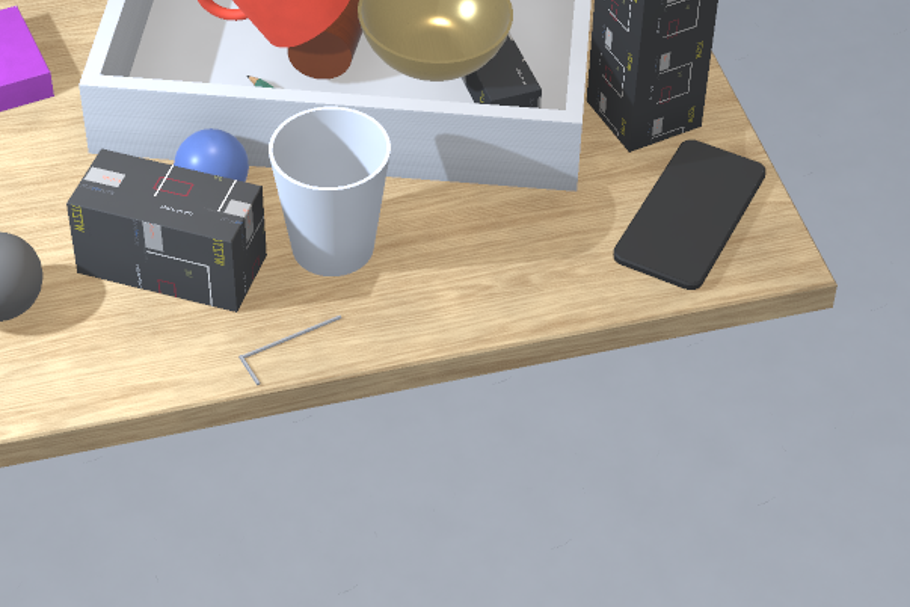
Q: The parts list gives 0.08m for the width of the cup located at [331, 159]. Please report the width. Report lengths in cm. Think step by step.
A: Real span = 8.0 cm (as stated)
No estimate is needed, so the answer is 8.0 cm.
